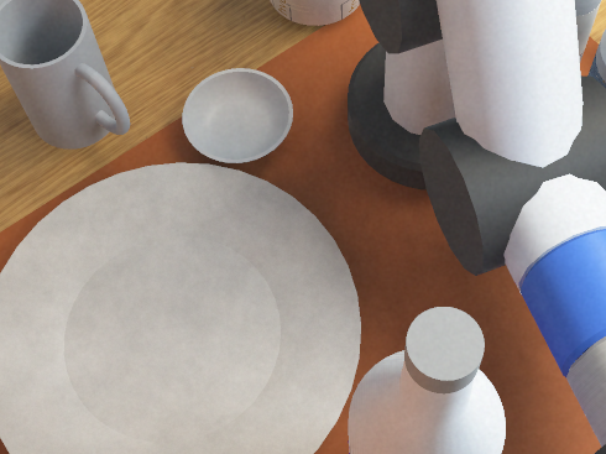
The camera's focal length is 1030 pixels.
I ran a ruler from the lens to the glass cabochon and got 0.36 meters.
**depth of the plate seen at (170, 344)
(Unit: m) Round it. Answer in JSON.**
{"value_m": 0.72}

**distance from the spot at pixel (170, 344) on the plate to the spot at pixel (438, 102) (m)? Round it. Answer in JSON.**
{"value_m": 0.25}

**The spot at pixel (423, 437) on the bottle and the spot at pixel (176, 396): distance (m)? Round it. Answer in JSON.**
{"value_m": 0.28}

